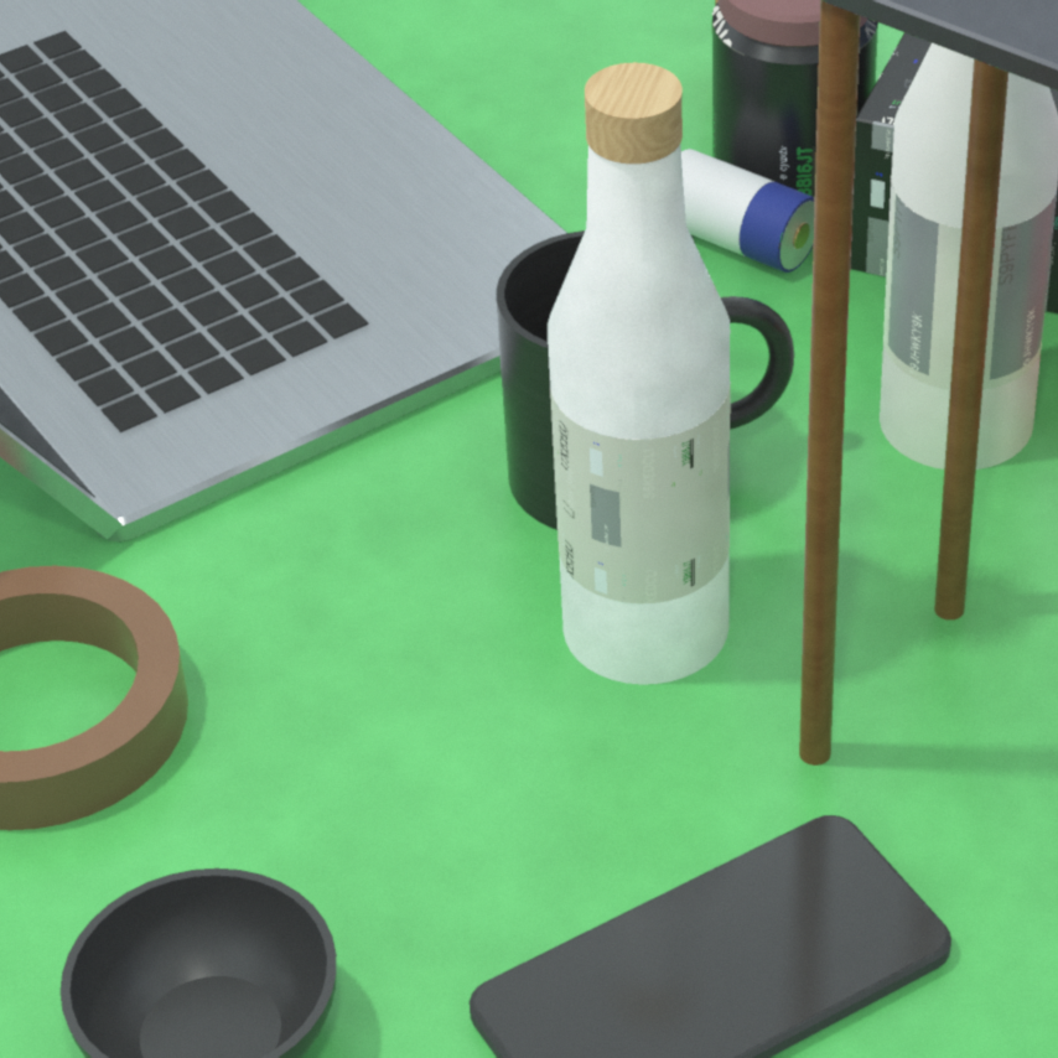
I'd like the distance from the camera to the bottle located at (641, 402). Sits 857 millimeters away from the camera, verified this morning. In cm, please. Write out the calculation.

Distance from the camera = 85.7 cm, as given
So the depth is 85.7 cm.
